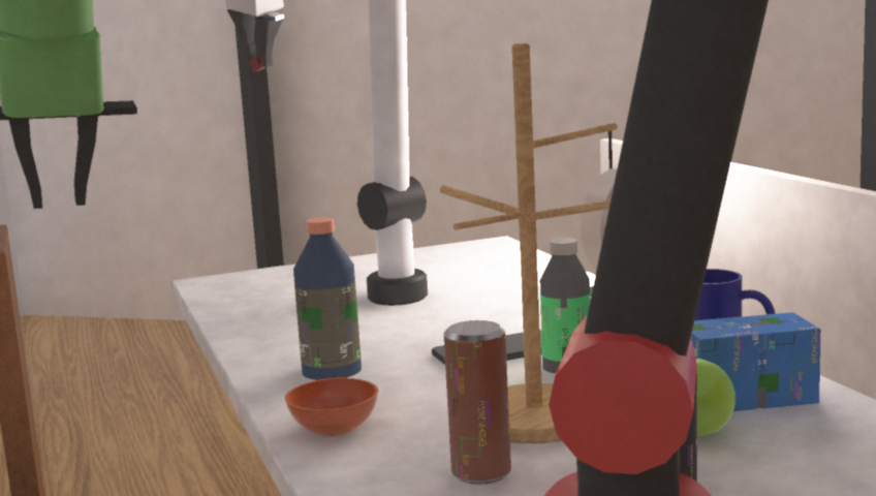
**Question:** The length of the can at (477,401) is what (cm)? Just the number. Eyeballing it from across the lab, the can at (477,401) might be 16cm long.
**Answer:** 14

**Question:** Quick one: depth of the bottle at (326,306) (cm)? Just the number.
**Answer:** 123.3

